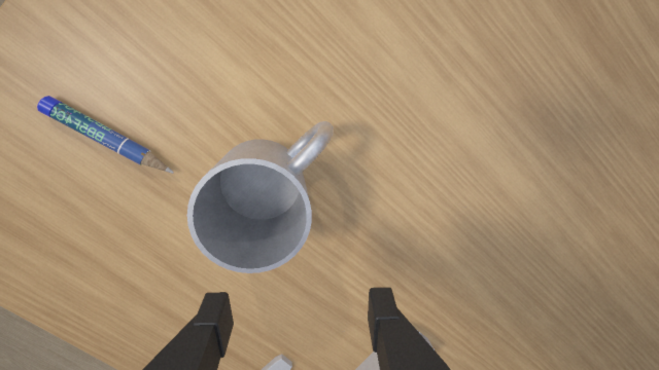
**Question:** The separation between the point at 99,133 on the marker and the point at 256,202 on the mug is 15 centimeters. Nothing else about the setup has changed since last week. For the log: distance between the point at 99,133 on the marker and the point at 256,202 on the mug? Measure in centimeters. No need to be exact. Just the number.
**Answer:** 15

